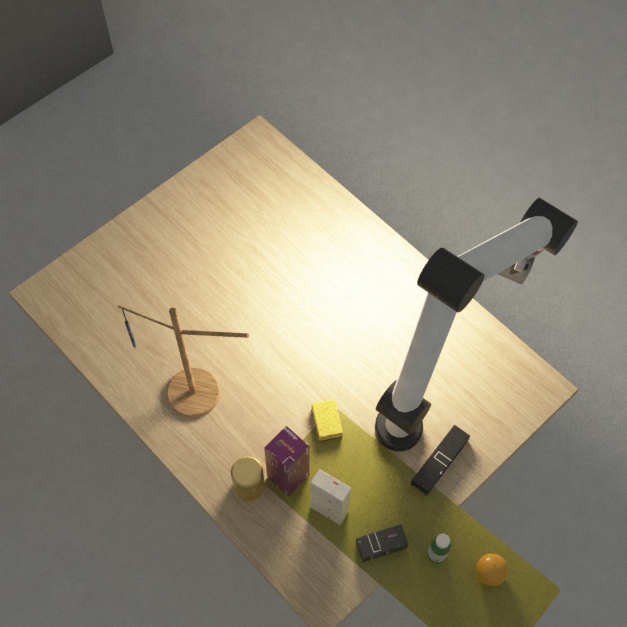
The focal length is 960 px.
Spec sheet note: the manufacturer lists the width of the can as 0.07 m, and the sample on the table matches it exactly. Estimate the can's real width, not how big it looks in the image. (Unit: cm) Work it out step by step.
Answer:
Actual size = 7.0 cm (as stated)
No estimate is needed, so the answer is 7.0 cm.
